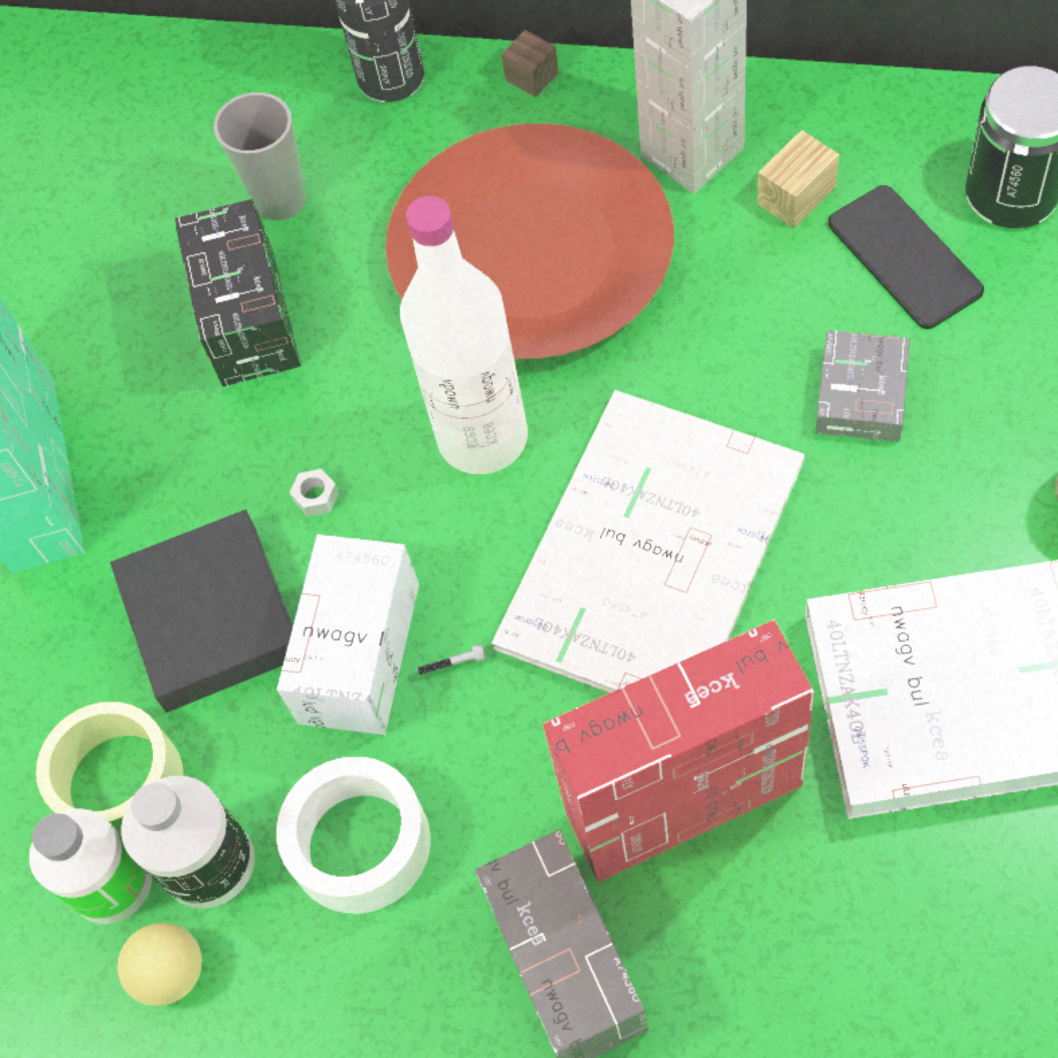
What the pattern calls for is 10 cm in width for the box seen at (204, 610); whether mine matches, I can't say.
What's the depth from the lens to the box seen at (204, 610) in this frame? Close to 135.6 cm.
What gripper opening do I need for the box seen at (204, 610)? Approximately 11.3 cm.
